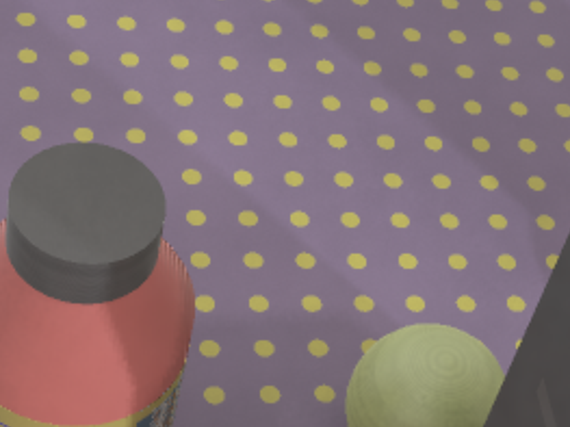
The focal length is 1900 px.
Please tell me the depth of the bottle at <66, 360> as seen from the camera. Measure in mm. 377 mm
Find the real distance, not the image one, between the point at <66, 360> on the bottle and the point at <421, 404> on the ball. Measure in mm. 96 mm
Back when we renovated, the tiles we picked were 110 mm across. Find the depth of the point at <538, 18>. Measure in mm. 575 mm
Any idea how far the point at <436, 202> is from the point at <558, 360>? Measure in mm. 177 mm
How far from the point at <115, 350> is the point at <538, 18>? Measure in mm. 241 mm
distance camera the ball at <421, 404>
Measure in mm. 436 mm
